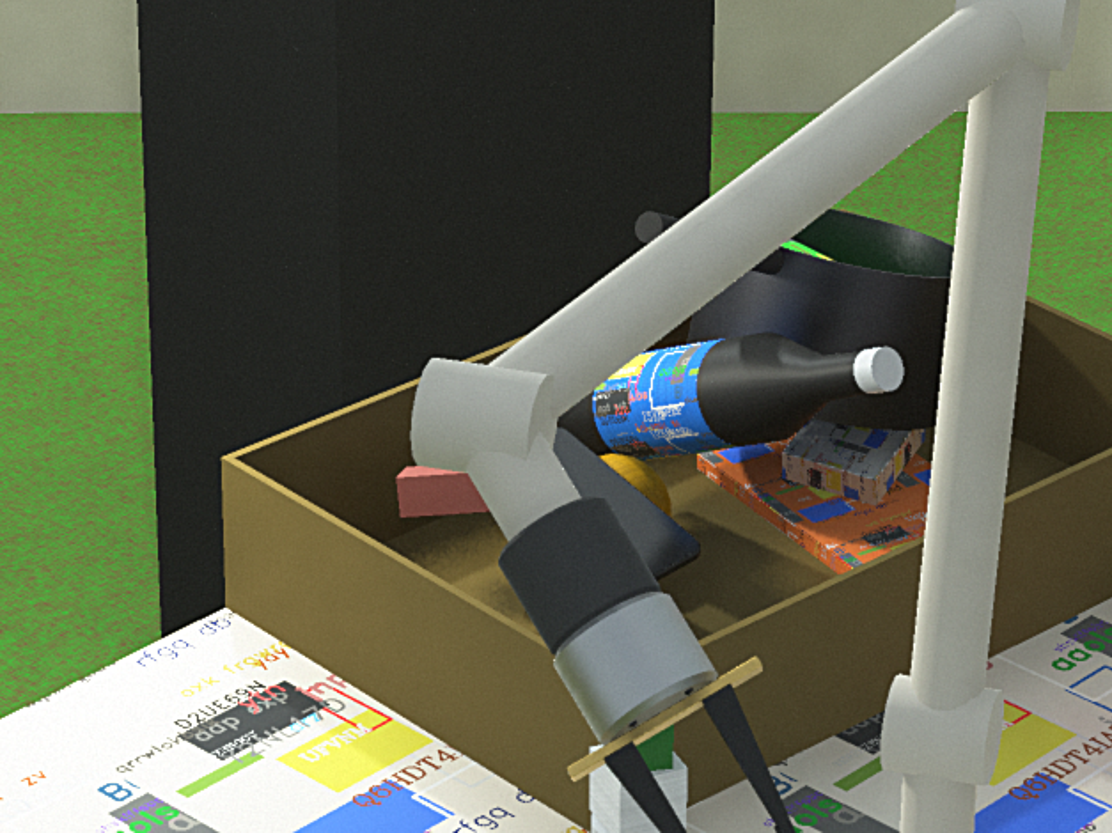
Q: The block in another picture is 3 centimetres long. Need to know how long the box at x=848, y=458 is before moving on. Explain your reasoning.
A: Distance ~ 345.2 cm
Edge pixels: (782, 456), (902, 467)
Apparent span = sqrt((902 - 782)**2 + (467 - 456)**2) = 121 px
Focal length ~ 4770 px
Actual span = distance * apparent span / focal length = 345.2 * 121 / 4770 = 8.8 cm
